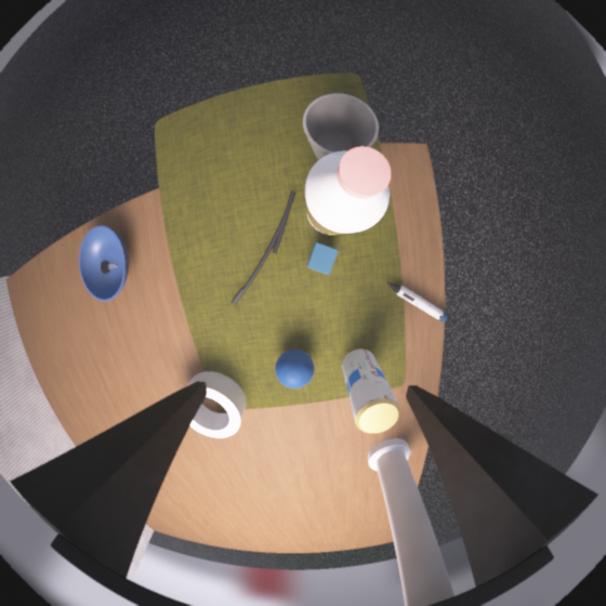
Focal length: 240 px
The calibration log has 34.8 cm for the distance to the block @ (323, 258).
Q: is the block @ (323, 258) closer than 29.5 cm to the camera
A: Nope
